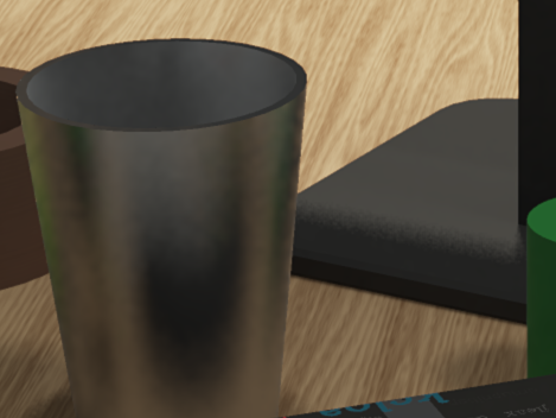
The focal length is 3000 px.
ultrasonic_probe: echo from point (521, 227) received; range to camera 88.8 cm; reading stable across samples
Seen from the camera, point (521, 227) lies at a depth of 88.8 cm.
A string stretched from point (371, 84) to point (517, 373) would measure 24.9 cm.
